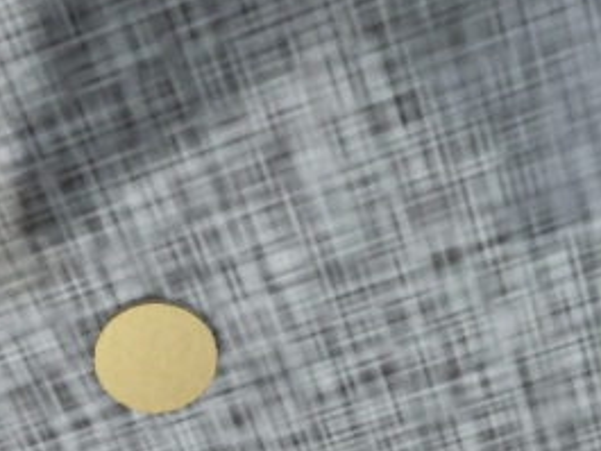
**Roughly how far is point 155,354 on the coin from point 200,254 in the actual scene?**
The straight-line distance between point 155,354 on the coin and point 200,254 is 2.1 cm.

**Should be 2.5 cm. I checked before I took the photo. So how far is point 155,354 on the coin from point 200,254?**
The direct distance between point 155,354 on the coin and point 200,254 works out to 2.5 cm.

